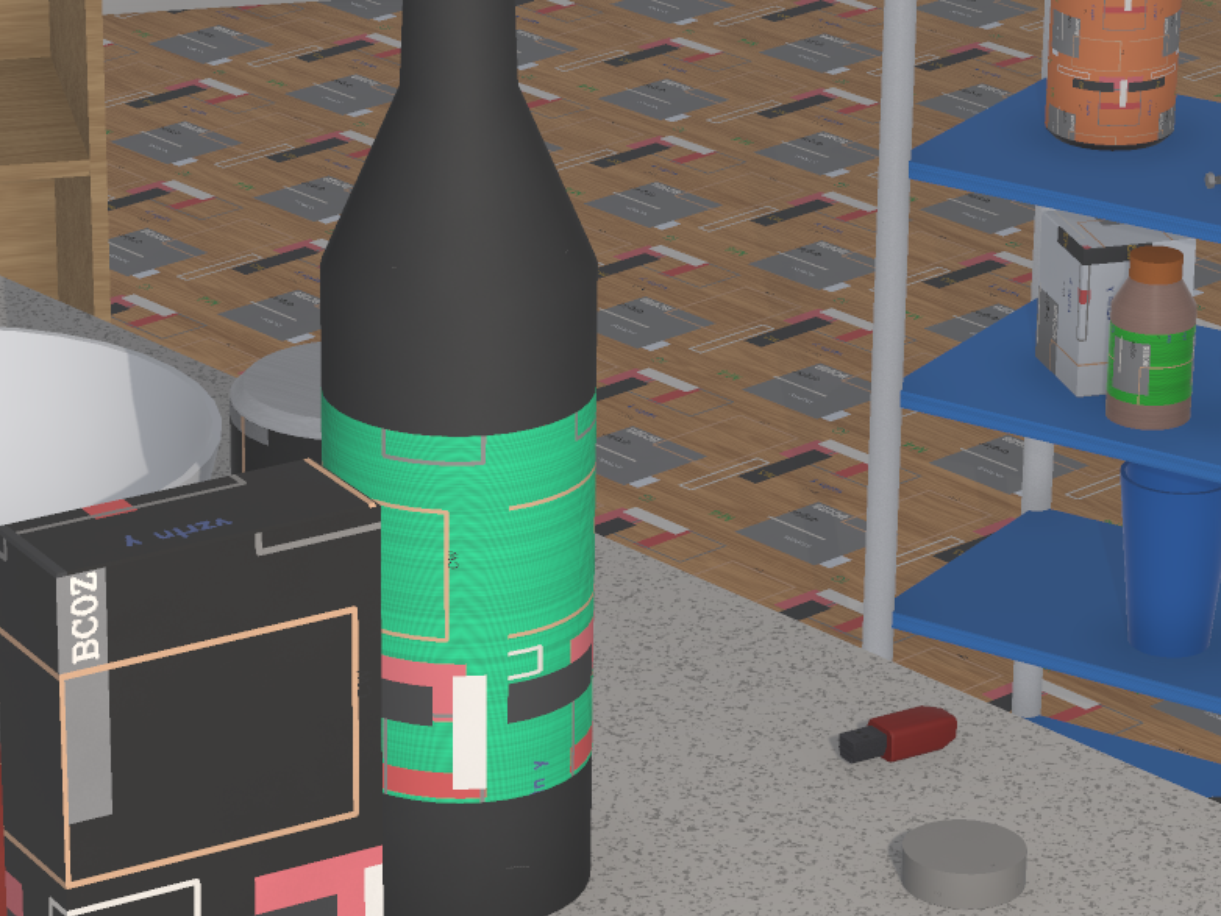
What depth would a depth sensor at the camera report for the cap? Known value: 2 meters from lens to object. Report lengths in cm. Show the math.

Distance from the camera = 200.0 cm (from the question)
No estimate is needed, so the answer is 200.0 cm.
